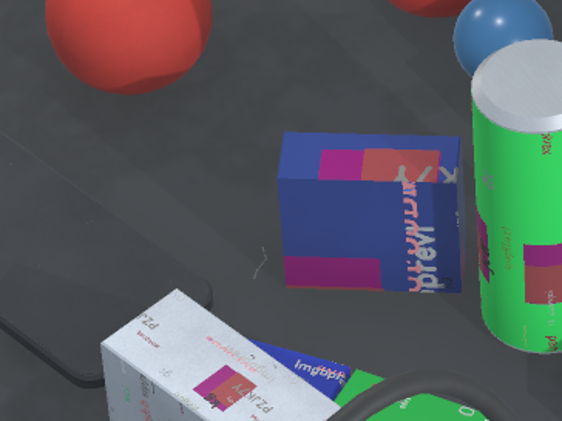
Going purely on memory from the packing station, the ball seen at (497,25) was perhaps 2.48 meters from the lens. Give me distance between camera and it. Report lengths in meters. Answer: 2.18 meters
